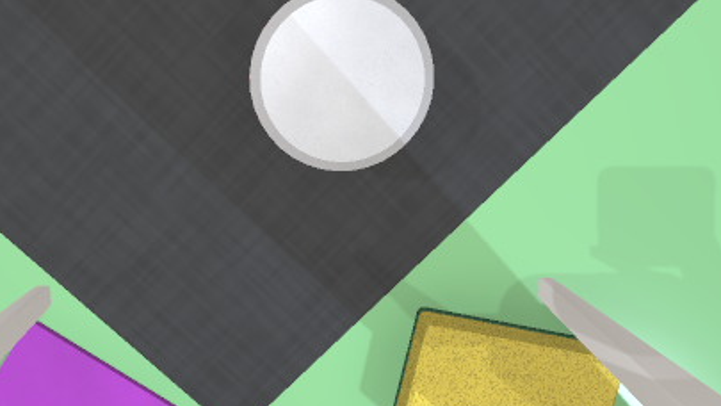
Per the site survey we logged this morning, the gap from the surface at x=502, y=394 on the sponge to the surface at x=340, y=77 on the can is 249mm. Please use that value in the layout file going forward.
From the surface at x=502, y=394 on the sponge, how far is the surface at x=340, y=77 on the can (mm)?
249
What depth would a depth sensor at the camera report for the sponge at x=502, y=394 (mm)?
448
